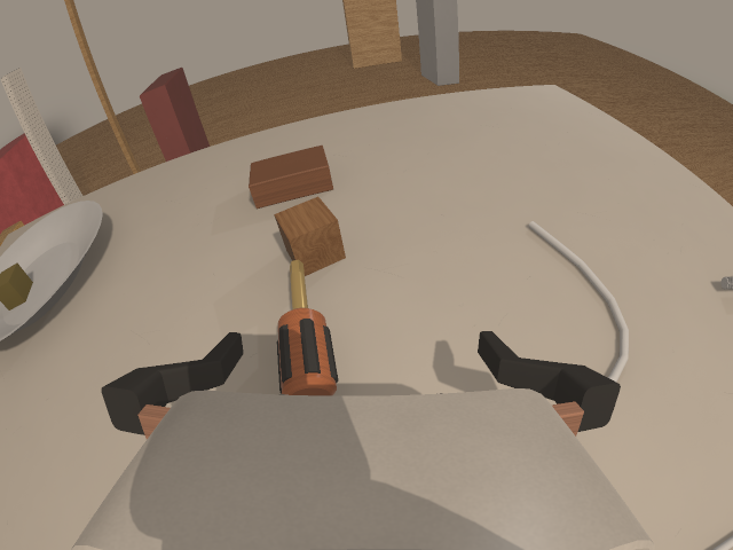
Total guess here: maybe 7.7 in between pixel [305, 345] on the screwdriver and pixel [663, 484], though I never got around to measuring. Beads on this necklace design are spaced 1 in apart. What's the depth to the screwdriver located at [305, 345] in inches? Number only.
5.8

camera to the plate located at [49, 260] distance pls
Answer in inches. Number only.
10.3

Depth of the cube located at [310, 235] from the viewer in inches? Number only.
7.6

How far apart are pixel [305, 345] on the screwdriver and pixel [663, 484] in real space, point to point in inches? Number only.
6.5

